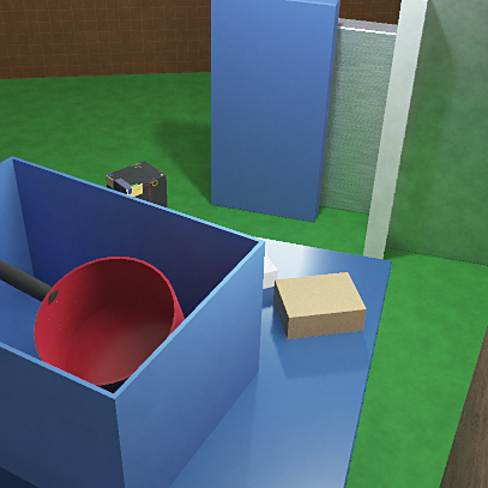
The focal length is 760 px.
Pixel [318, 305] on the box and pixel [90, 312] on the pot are 12.9 inches apart.
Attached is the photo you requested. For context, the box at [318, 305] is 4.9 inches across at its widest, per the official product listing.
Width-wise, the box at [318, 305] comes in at 4.9 inches.
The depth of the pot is 39 inches.
